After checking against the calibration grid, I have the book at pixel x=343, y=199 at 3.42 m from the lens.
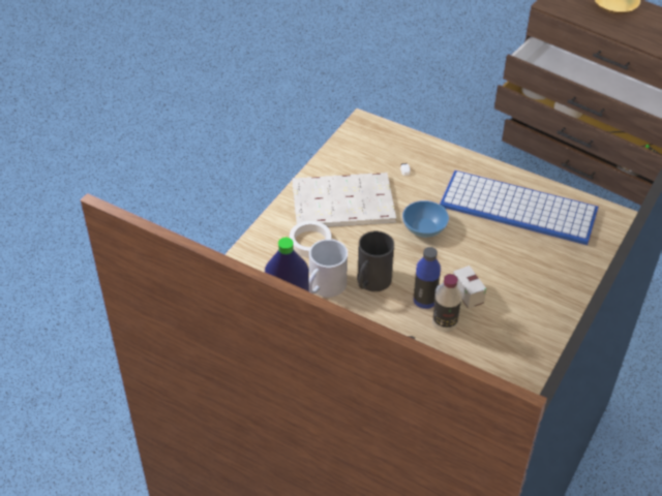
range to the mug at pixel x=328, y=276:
3.09 m
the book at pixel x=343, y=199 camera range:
3.42 m
